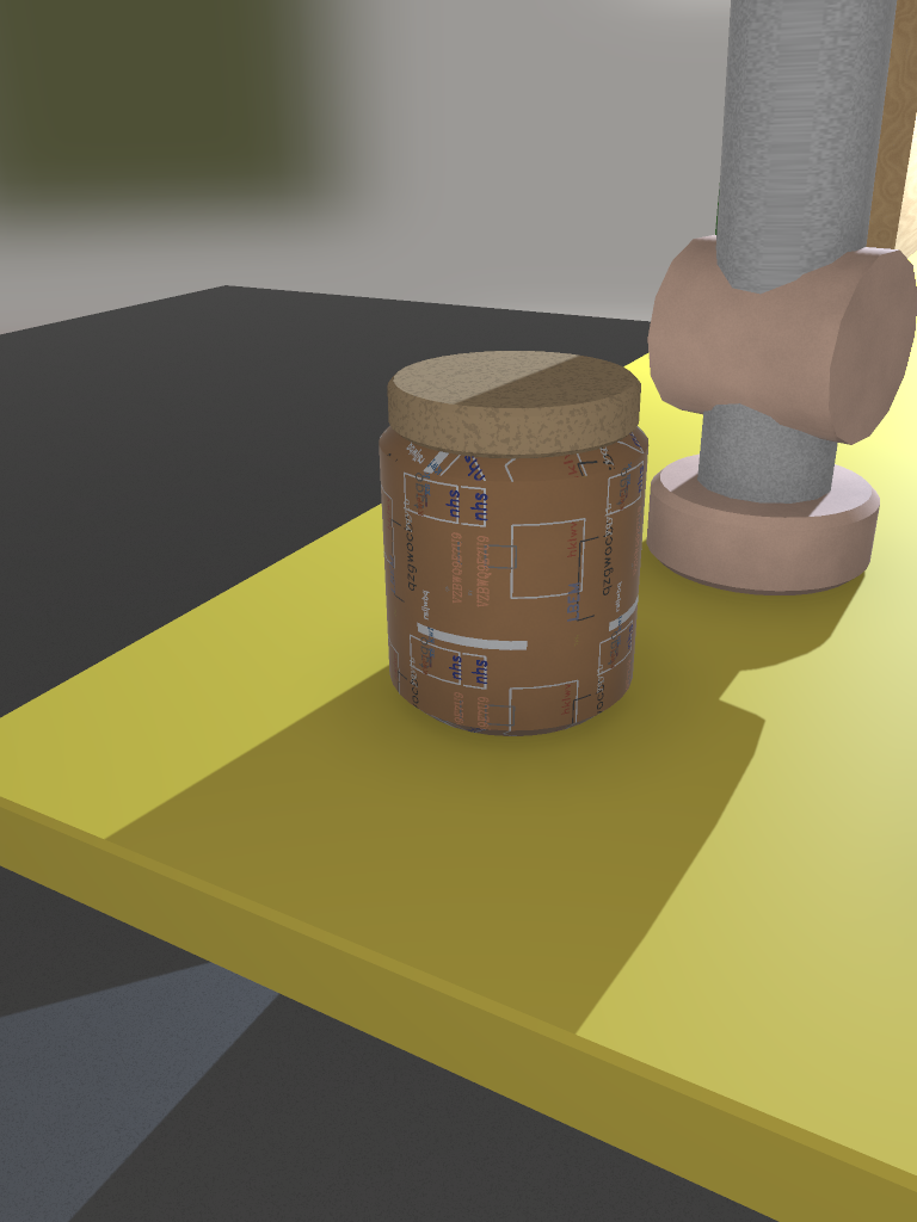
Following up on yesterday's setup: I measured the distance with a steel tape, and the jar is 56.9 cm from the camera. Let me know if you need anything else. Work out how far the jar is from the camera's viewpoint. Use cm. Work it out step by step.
Distance from the camera = 56.9 cm (your figure)
Answer: 56.9 cm
